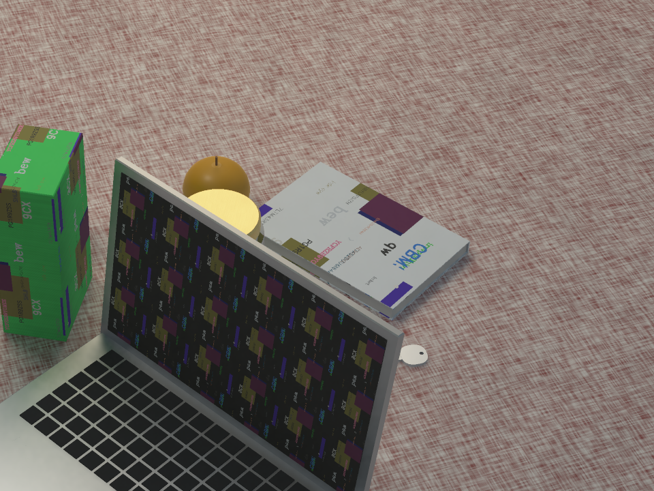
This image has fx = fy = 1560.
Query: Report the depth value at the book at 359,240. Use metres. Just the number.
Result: 1.56
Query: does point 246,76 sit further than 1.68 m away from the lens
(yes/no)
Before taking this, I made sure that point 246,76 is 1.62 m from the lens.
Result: No
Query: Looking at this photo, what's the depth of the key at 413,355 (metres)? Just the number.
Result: 1.33
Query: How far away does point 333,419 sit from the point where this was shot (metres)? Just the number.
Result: 1.16
